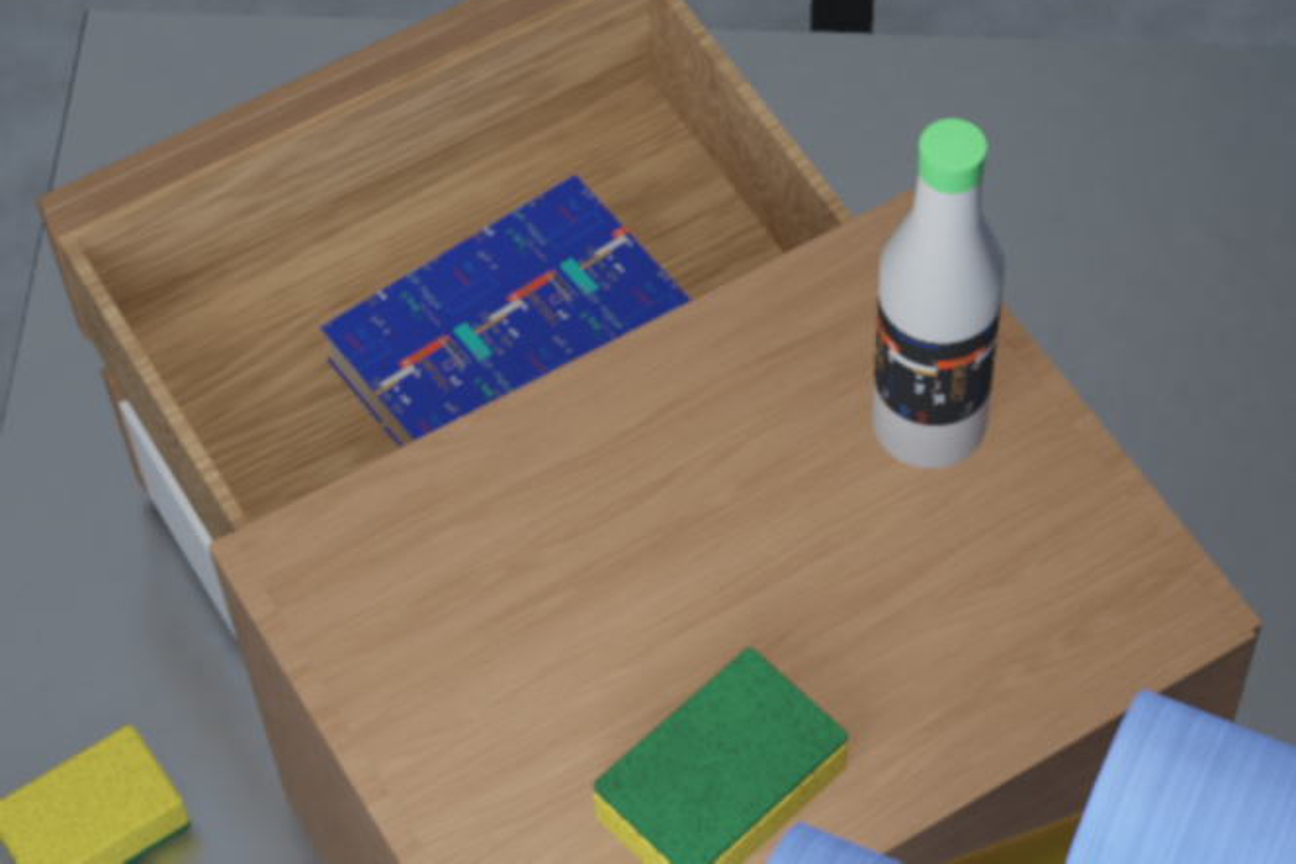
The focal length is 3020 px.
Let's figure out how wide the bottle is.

0.06 metres

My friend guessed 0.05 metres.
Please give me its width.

0.06 metres

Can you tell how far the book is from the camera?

1.72 metres

